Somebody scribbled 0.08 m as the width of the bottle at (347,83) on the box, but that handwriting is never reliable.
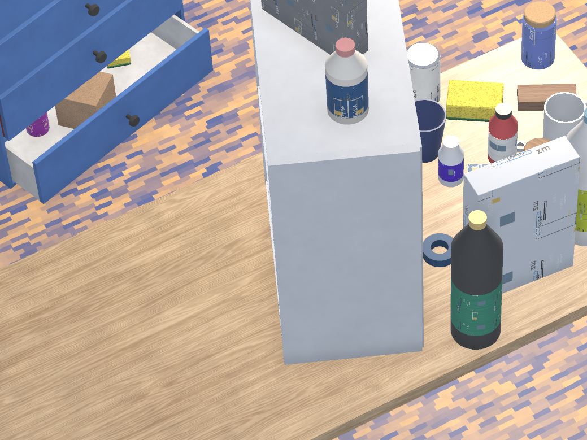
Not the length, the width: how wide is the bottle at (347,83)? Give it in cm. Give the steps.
Depth ≈ 389.9 cm
Edges: (326, 82), (367, 80)
Span in pixels = √((367 - 326)² + (82 - 80)²) = 41 px
Focal length ≈ 2490 px
Real span = depth · span in pixels / focal length = 389.9 · 41 / 2490 = 6.4 cm
